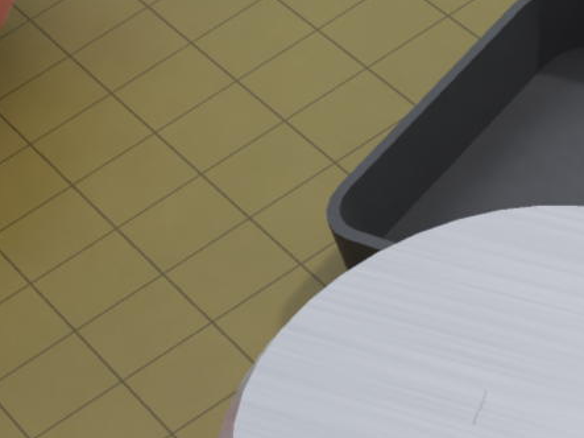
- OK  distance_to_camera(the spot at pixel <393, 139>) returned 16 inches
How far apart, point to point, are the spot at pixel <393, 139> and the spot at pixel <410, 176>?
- 0.3 inches
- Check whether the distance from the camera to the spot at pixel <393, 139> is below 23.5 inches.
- Yes
